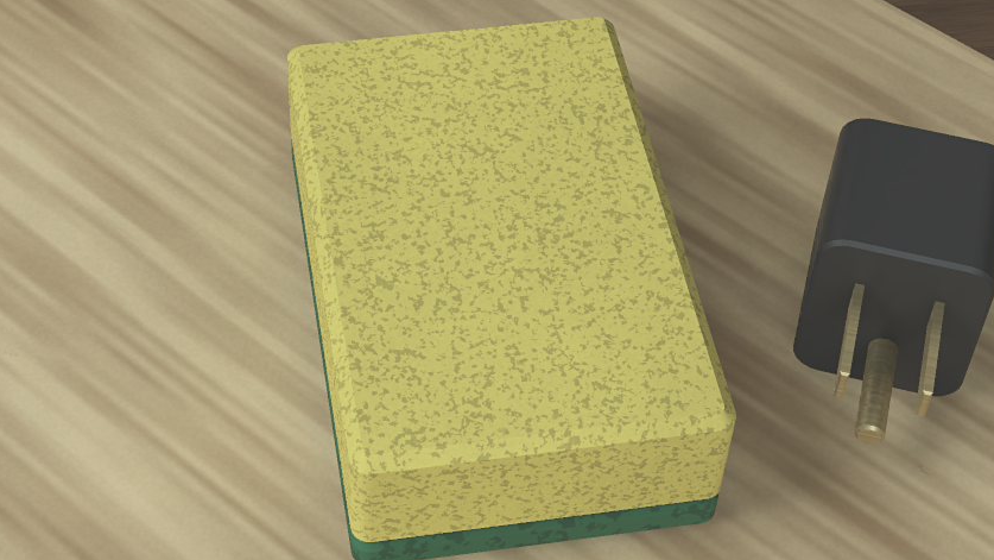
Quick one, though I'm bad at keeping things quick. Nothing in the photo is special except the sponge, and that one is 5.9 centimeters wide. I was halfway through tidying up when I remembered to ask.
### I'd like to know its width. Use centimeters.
5.9 centimeters

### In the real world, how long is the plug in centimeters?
5.2 centimeters

